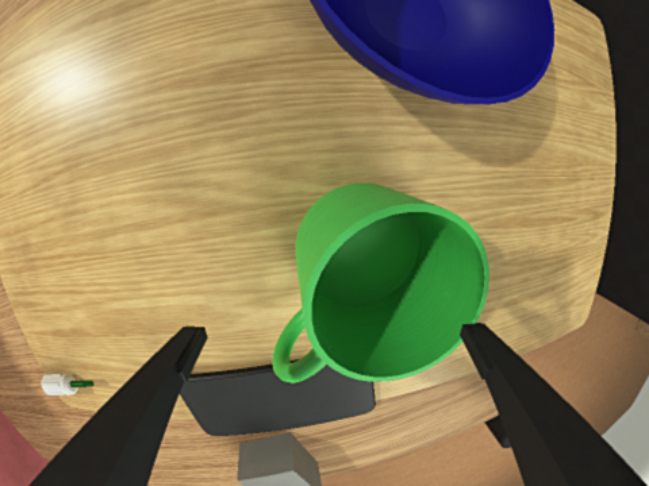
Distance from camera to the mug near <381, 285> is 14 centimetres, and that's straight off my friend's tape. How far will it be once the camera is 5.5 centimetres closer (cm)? 8.5 centimetres
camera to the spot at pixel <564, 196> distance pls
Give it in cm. 14.5 centimetres
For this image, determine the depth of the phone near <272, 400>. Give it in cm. 15 centimetres
